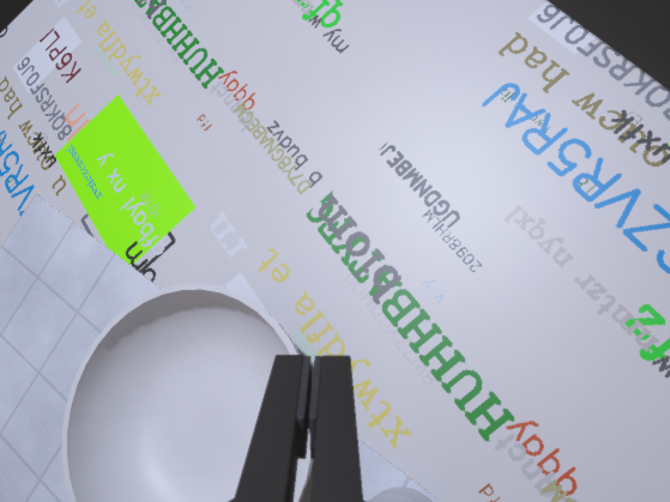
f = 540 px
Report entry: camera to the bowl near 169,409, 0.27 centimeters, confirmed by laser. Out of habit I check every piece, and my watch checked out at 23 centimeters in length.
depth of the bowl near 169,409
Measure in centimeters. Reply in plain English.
It looks closer to 27.3 centimeters, so I'd double-check that 0.27 centimeters.

